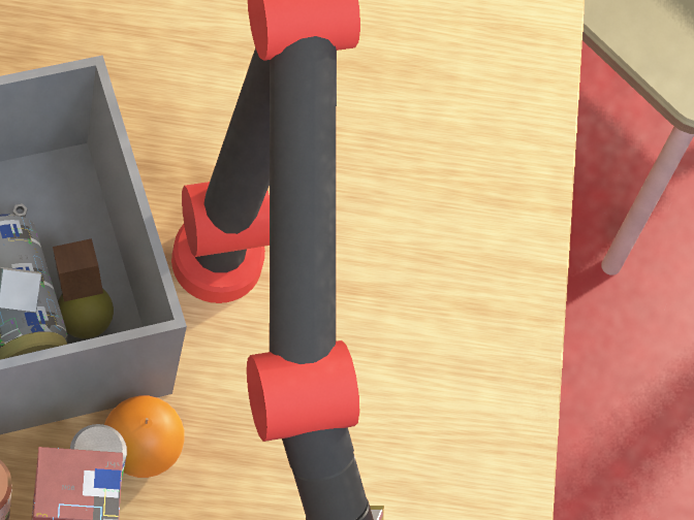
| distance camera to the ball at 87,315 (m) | 2.7 |
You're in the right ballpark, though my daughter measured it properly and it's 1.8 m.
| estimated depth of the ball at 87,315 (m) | 1.8 |
